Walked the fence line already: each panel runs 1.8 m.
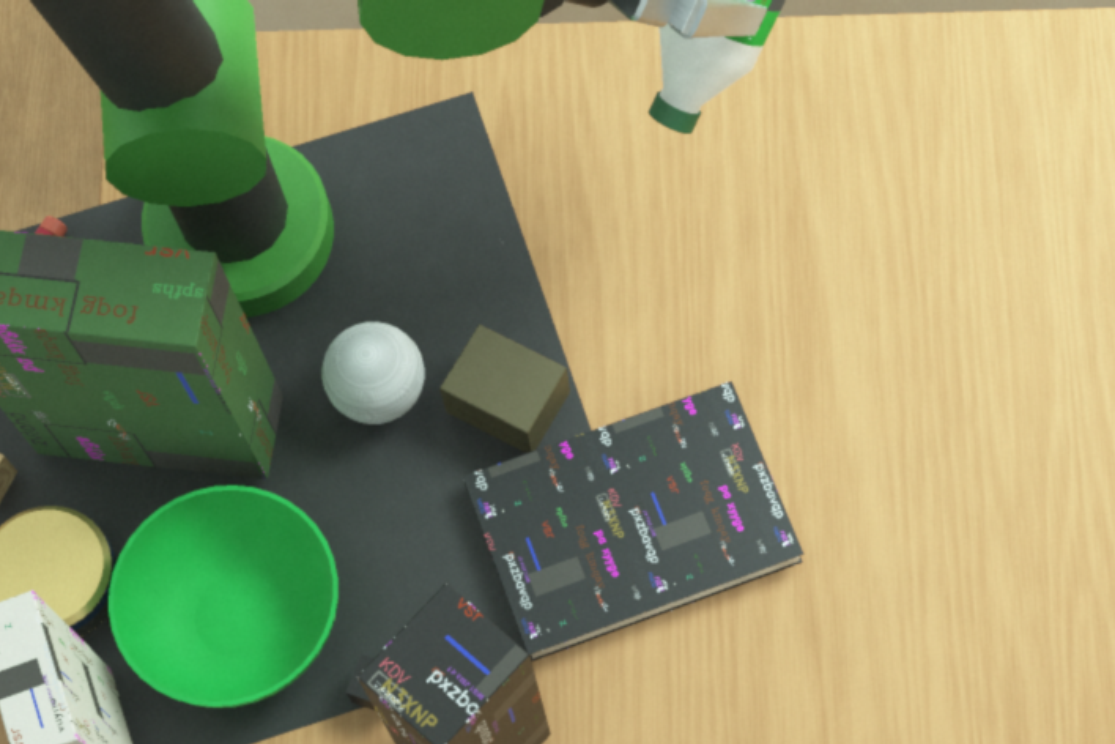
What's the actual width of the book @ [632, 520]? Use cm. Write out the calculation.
Depth ≈ 143.4 cm
Edge pixels: (601, 427), (668, 611)
Apparent size = sqrt((668 - 601)^2 + (611 - 427)^2) = 196 px
Focal length ≈ 2210 px
Real size = depth * apparent size / focal length = 143.4 * 196 / 2210 = 12.7 cm
